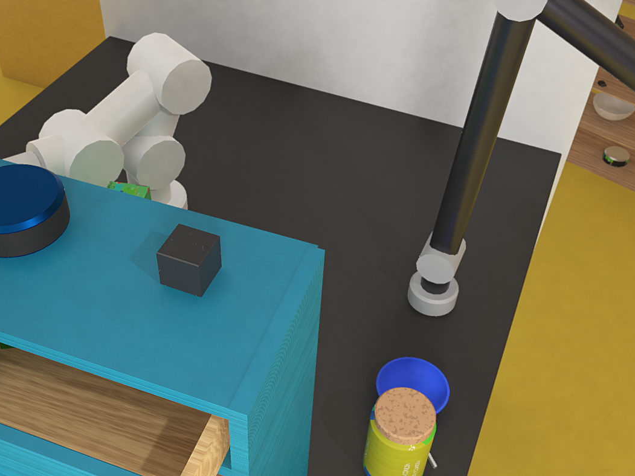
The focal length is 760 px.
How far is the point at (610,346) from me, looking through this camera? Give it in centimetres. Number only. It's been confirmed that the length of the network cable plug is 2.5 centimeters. 212.6
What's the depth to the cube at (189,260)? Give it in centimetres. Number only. 55.9
